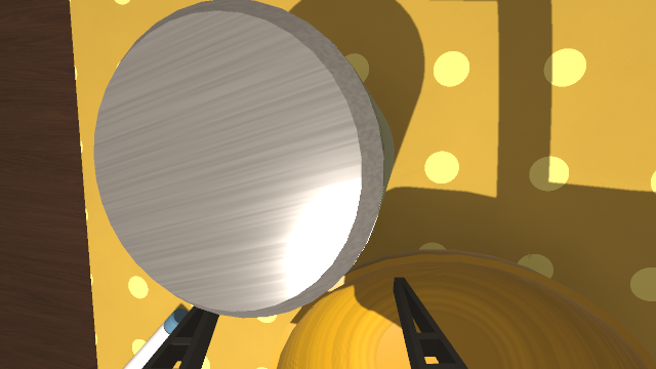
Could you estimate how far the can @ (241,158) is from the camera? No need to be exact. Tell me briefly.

Somewhere near 6 cm.

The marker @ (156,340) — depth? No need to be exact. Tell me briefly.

Close to 20 cm.

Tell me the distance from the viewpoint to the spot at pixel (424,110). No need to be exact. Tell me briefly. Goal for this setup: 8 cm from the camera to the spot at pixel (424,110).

Roughly 16 cm.

